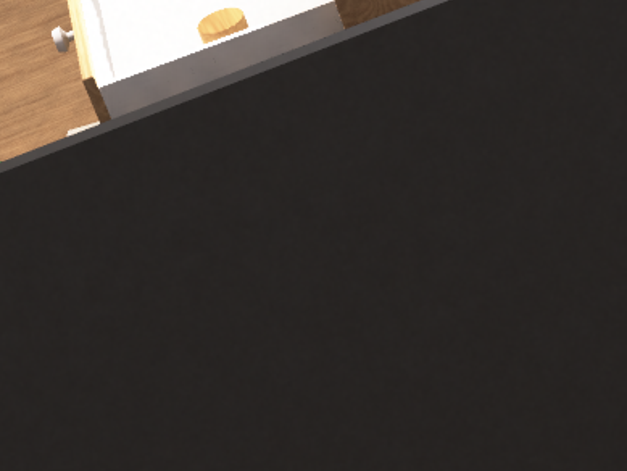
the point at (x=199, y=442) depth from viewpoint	258 centimeters.
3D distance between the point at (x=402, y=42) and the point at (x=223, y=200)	22 centimeters.
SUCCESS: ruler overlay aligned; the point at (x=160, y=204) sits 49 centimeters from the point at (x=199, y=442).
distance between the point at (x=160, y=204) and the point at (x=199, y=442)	49 centimeters.
